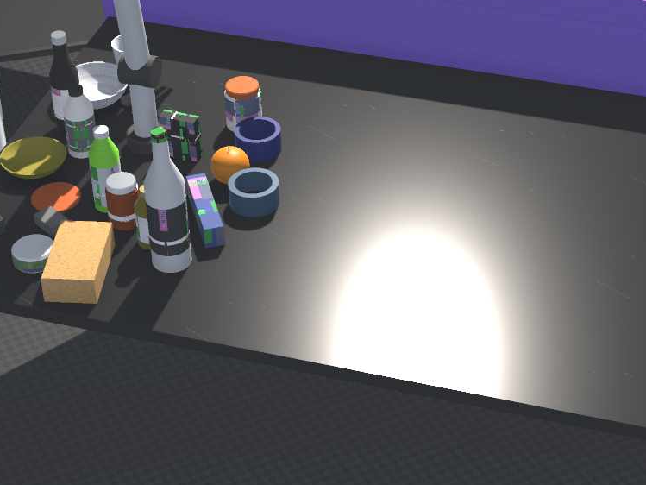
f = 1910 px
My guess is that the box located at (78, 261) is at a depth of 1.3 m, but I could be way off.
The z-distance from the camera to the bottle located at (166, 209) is 3.55 m.
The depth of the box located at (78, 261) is 3.58 m.
